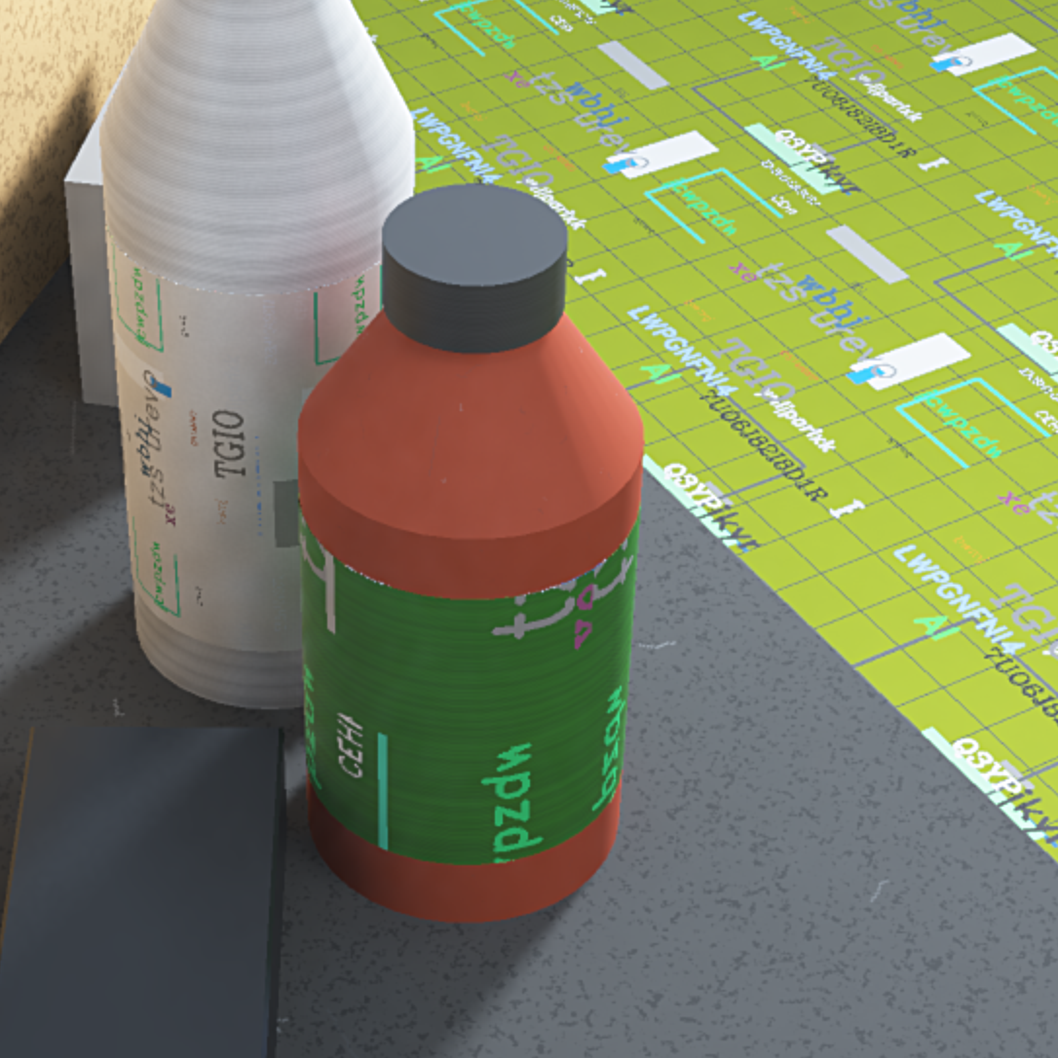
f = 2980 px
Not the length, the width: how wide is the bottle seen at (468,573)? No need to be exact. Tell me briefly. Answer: In reality, the bottle seen at (468,573) is 6 centimeters wide.
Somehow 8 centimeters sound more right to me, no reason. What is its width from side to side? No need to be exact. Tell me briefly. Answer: The width of the bottle seen at (468,573) is 6 centimeters.
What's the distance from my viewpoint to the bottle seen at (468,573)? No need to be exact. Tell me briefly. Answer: The depth of the bottle seen at (468,573) is 49 centimeters.
